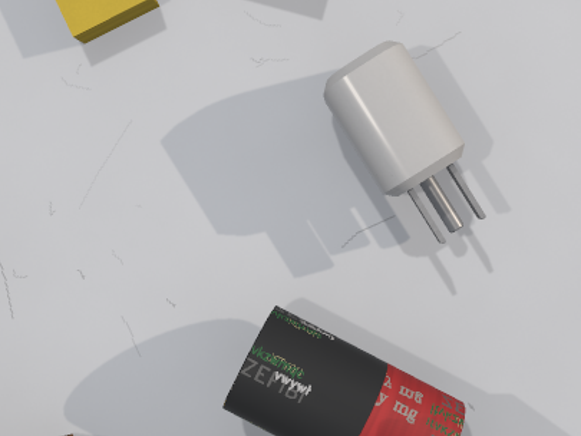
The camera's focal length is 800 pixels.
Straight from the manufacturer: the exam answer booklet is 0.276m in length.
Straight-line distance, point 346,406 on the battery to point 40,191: 0.116m.
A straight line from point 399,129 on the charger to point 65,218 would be 0.109m long.
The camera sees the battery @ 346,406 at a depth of 0.212m.
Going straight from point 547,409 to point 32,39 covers 0.195m.
